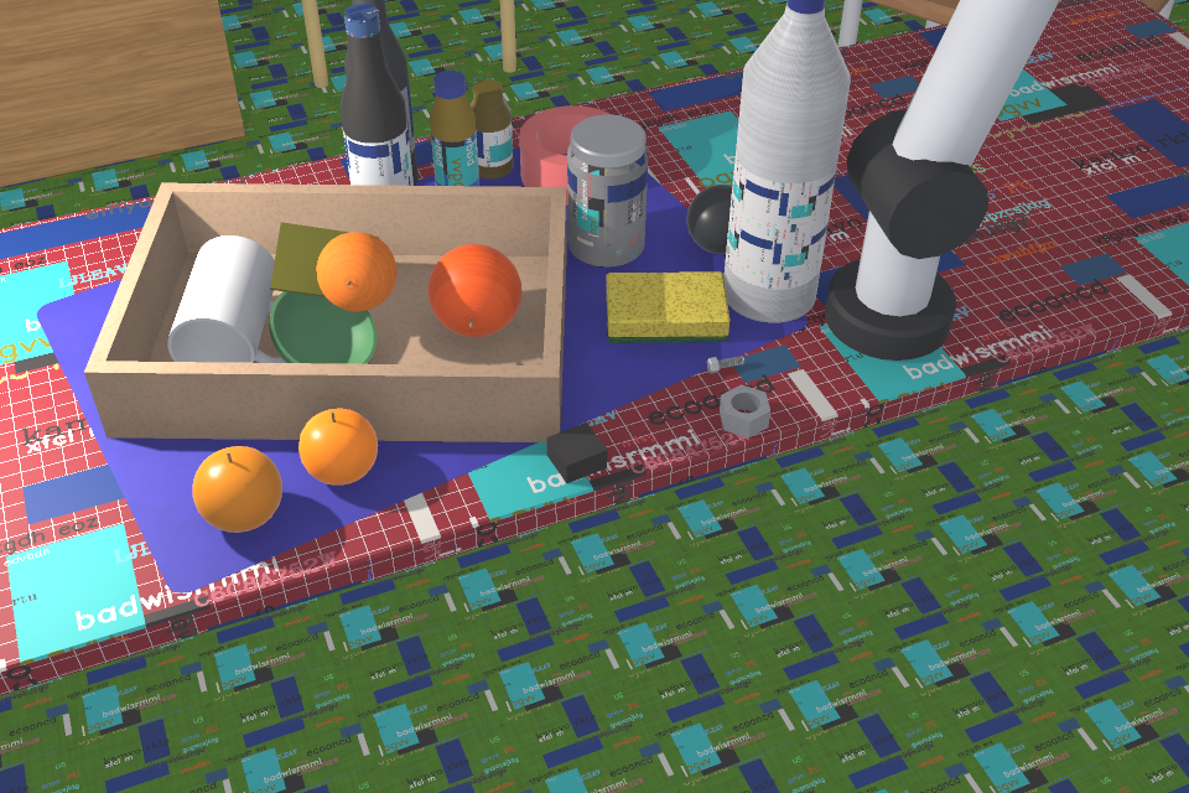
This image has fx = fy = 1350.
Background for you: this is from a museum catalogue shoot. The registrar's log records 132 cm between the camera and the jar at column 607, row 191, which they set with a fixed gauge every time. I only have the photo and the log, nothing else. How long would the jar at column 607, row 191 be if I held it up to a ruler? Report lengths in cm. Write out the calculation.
Depth = 132.0 cm (from the question)
Edge pixels: (608, 115), (608, 267)
Size in the image = 267 - 115 = 152 px
Actual size = depth * size in the image / focal length = 132.0 * 152 / 1350 = 14.9 cm
